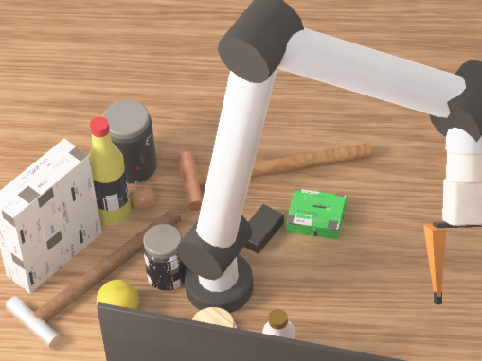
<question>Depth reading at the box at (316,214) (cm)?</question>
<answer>Roughly 388 cm.</answer>
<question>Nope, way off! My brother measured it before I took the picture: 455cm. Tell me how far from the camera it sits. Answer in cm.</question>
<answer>The answer is 455 cm.</answer>
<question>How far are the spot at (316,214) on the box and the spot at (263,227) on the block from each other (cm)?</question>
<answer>It comes to 11 cm.</answer>
